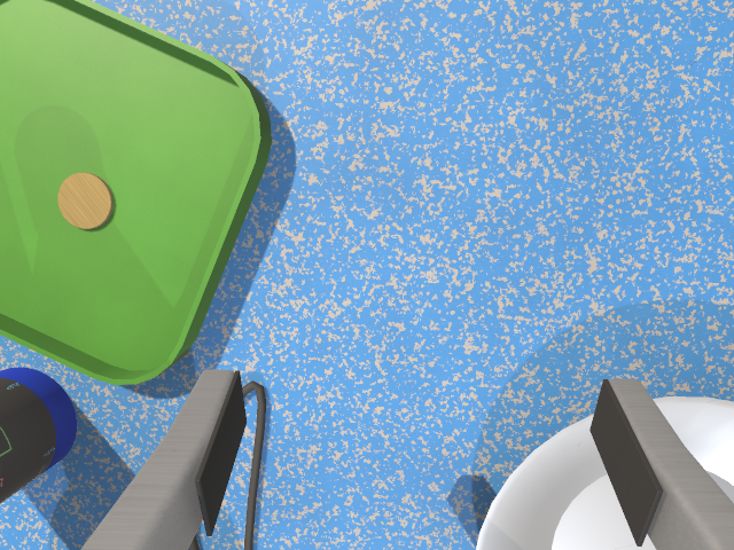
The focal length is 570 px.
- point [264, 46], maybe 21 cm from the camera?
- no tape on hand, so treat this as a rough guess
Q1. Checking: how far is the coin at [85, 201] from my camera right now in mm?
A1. Approximately 251 mm.

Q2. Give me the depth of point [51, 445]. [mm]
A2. Approximately 256 mm.

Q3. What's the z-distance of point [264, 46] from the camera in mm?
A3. Approximately 237 mm.

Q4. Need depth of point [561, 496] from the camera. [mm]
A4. Approximately 242 mm.

